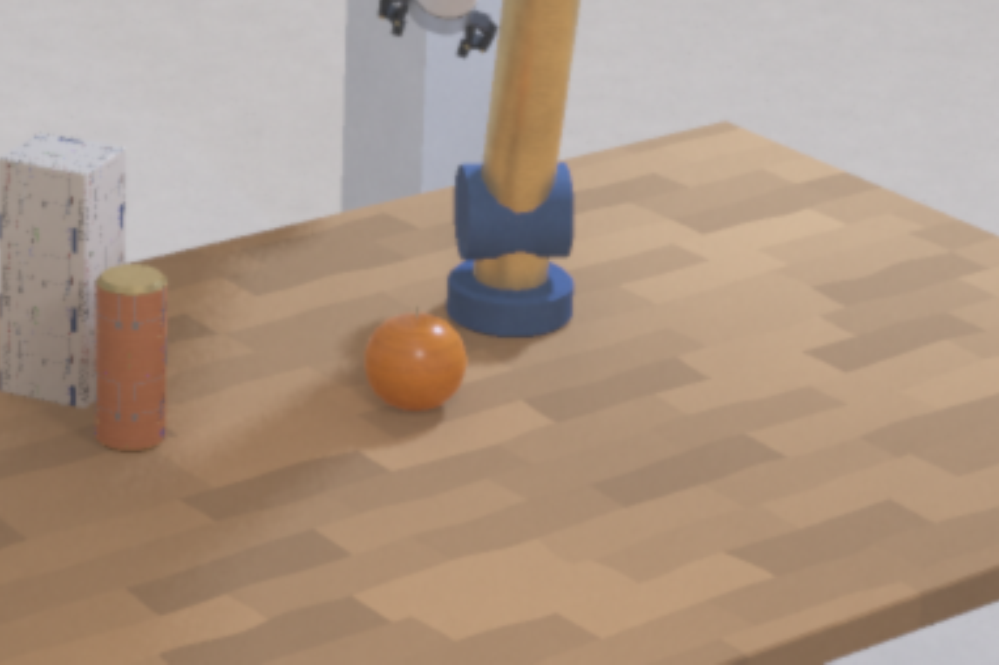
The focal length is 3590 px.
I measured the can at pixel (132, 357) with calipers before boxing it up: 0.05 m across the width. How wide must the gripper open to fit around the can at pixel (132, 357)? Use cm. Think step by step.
True span ≈ 5.0 cm, as given
There's nothing to calculate: the width is 5.0 cm.
